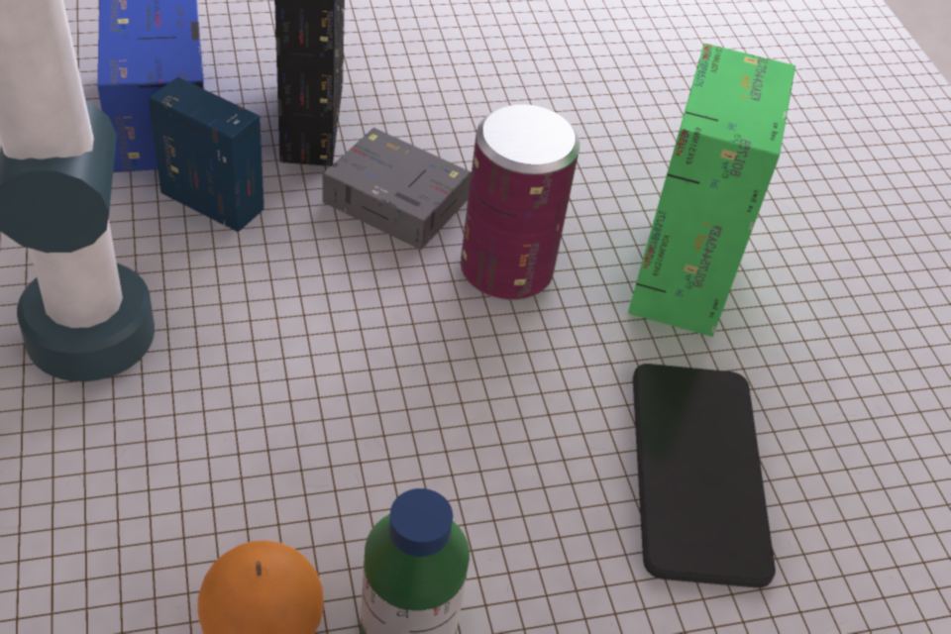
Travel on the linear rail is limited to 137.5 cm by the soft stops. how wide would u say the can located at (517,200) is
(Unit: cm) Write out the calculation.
Distance ≈ 76.6 cm
Opposite edges: (469, 193), (566, 212)
Size in pixels = √((566 - 469)² + (212 - 193)²) = 99 px
Focal length ≈ 1190 px
Physical size = distance × size in pixels / focal length = 76.6 × 99 / 1190 = 6.4 cm
